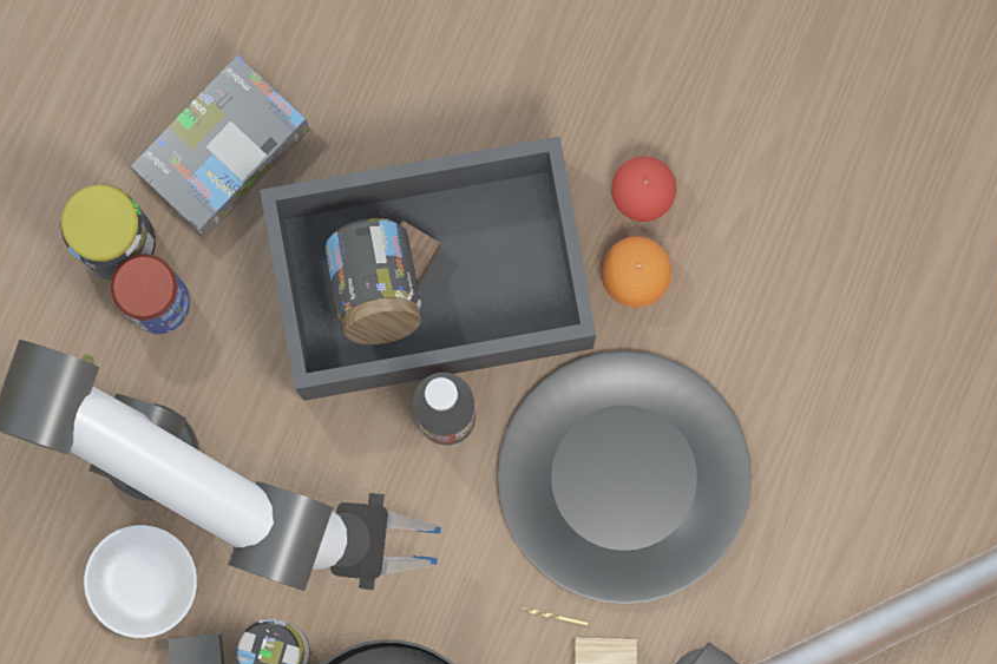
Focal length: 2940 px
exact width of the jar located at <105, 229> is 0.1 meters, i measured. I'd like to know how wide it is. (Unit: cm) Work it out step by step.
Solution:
True size ≈ 10.0 cm (your figure)
No estimate is needed, so the answer is 10.0 cm.
